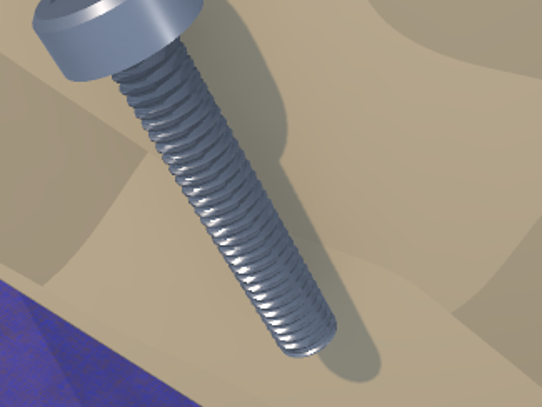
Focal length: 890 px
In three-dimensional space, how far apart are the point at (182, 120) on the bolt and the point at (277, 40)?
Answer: 2.2cm.
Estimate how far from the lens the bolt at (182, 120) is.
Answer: 13.3cm.
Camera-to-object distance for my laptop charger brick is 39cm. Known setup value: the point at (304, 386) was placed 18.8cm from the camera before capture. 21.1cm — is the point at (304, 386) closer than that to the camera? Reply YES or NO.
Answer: YES.
